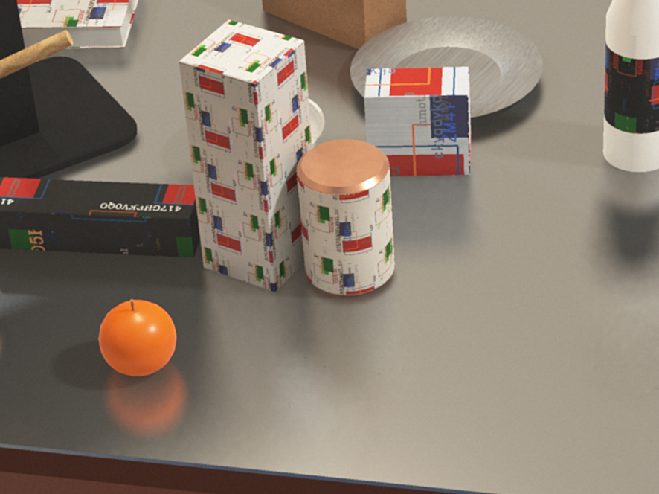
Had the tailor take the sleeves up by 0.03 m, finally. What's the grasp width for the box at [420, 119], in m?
Around 0.09 m
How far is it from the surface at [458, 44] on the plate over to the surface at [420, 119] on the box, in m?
Around 0.22 m
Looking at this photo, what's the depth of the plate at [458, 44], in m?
Around 2.03 m
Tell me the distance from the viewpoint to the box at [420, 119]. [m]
Around 1.84 m
